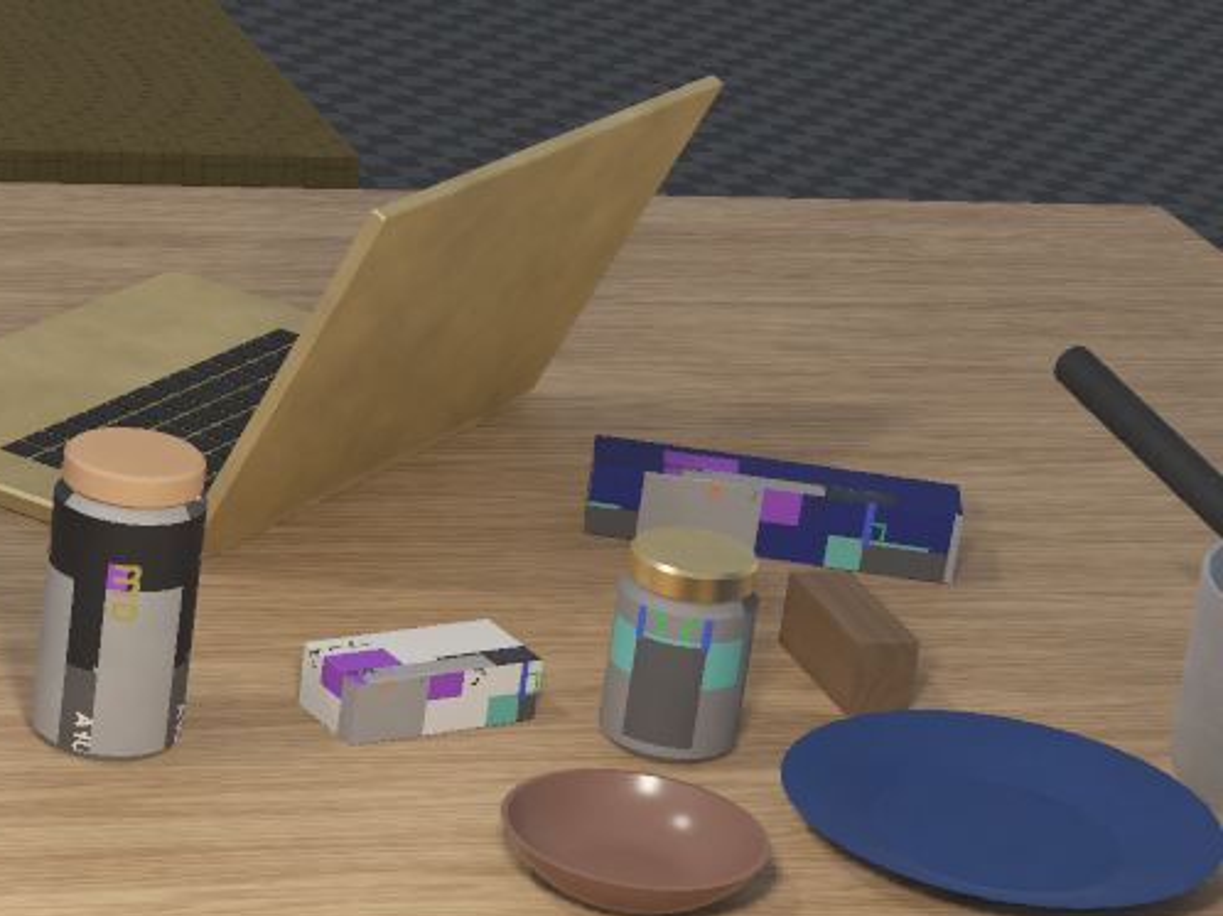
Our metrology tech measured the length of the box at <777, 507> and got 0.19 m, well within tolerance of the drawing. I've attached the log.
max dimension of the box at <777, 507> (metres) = 0.19
